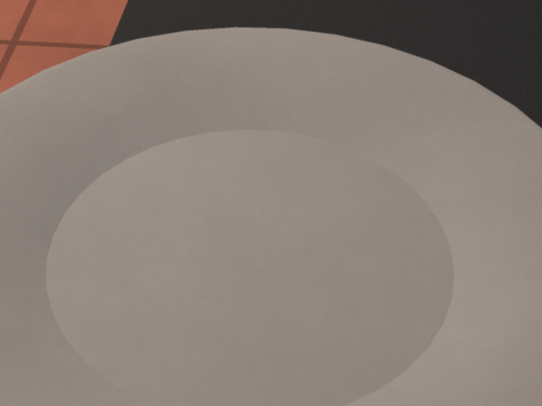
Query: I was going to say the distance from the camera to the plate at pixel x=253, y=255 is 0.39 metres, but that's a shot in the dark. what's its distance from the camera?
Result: about 0.349 metres
